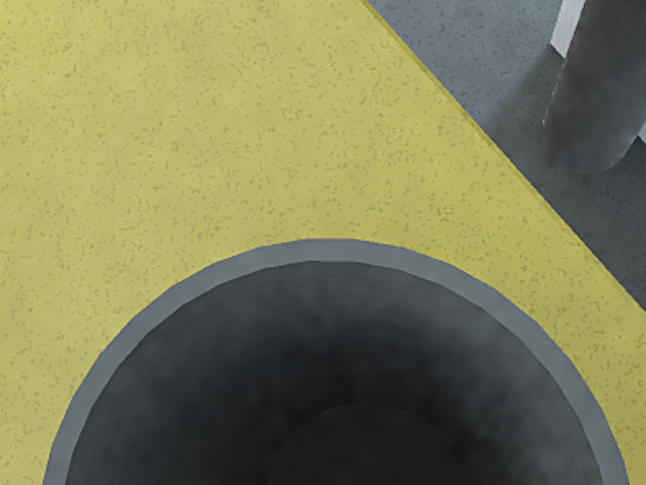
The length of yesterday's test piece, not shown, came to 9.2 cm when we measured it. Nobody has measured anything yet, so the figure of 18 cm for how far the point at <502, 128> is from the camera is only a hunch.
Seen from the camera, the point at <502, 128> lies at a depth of 105.4 cm.
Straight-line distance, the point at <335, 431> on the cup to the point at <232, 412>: 5.2 cm.
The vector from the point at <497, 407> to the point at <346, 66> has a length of 11.8 cm.
